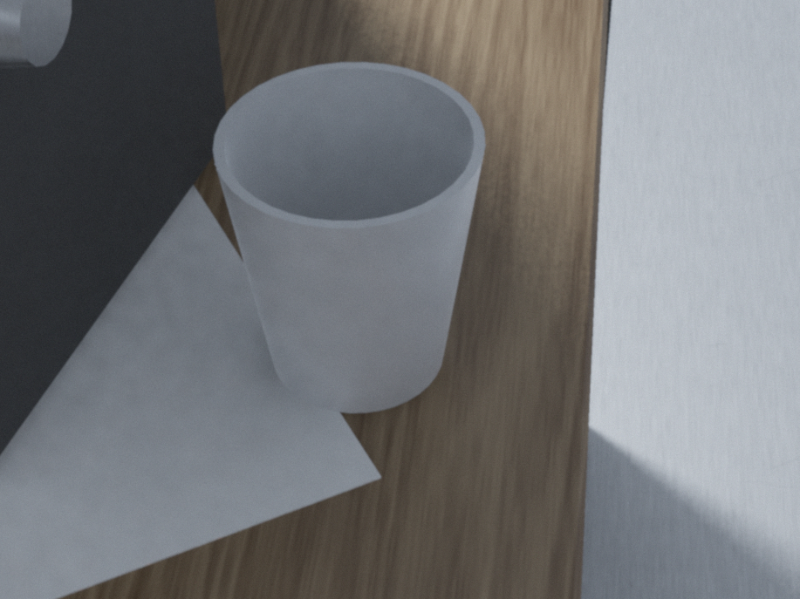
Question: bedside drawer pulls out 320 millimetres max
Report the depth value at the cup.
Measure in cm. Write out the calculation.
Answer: True size ≈ 6.5 cm
Opposite edges: (229, 211), (462, 258)
Size in pixels = sqrt((462 - 229)^2 + (258 - 211)^2) = 238 px
Focal length ≈ 1730 px
Depth = focal length * true size / size in pixels = 1730 * 6.5 / 238 = 47.2 cm
